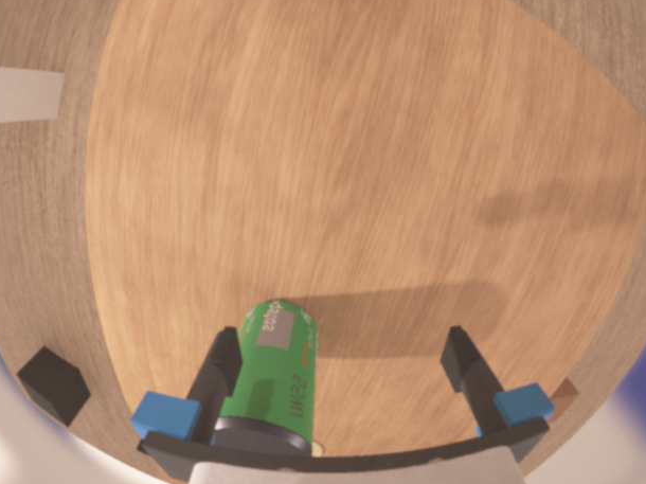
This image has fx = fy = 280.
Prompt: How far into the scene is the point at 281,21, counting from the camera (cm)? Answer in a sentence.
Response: I'd say 15.1cm.

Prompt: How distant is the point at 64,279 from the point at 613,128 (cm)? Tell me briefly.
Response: Roughly 241.6cm in a straight line.

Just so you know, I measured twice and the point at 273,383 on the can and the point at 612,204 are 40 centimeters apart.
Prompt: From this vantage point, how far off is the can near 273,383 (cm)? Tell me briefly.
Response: 14.8cm.

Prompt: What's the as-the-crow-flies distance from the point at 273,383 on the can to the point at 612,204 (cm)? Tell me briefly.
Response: 40cm

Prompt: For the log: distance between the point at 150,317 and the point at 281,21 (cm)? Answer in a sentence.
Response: I get 30.5cm.

